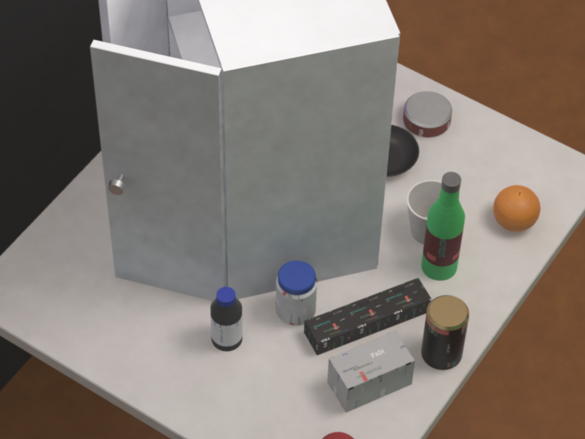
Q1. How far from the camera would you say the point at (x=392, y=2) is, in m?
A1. 4.3

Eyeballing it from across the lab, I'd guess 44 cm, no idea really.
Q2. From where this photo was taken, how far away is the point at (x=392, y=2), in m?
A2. 4.3

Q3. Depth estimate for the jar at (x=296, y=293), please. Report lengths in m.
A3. 2.75

